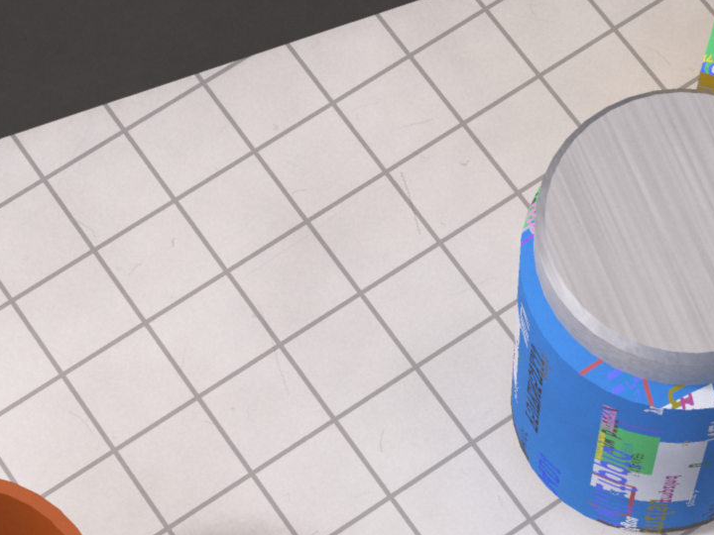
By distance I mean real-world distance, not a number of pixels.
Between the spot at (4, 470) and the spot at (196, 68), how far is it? 118mm.
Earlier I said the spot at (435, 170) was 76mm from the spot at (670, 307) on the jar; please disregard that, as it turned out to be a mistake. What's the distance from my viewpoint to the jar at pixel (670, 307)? 496mm.
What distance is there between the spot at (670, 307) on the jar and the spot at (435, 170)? 148mm.
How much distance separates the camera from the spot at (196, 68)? 645mm.
